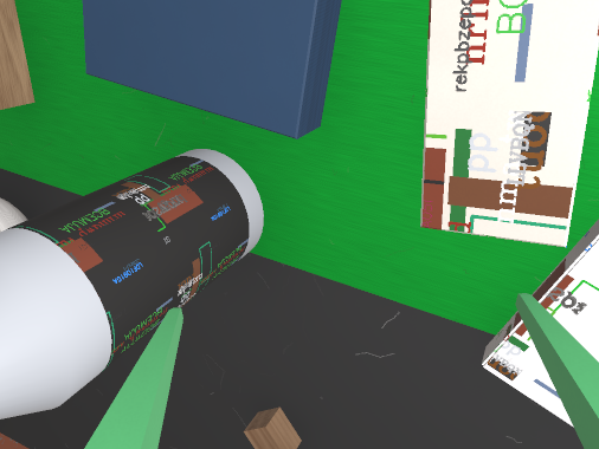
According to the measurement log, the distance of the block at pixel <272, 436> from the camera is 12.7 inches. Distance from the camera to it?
Relative to the camera, the block at pixel <272, 436> sits at a depth of 12.7 inches.
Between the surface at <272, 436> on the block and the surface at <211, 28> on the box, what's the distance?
The direct distance between the surface at <272, 436> on the block and the surface at <211, 28> on the box works out to 9.4 inches.
